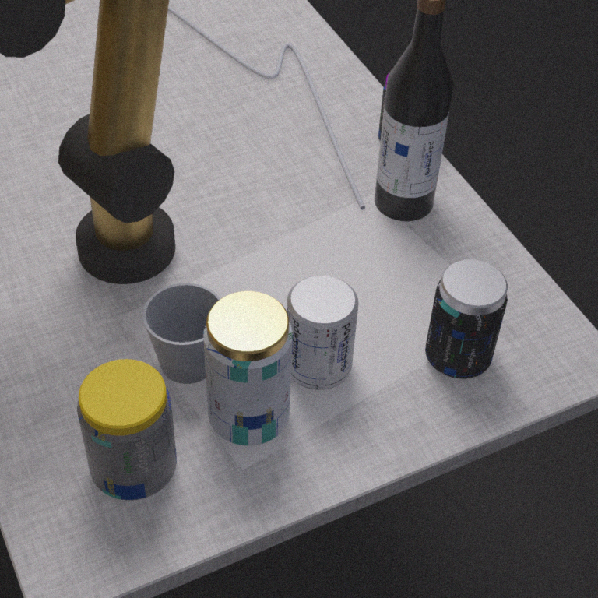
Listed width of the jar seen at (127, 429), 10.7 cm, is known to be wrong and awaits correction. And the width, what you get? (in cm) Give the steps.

Depth ≈ 99.3 cm
Endpoints: (82, 438), (172, 420)
Size in the image = √((172 − 82)² + (438 − 420)²) = 92 px
Focal length ≈ 1060 px
True size = depth × size in the image / focal length = 99.3 × 92 / 1060 = 8.6 cm
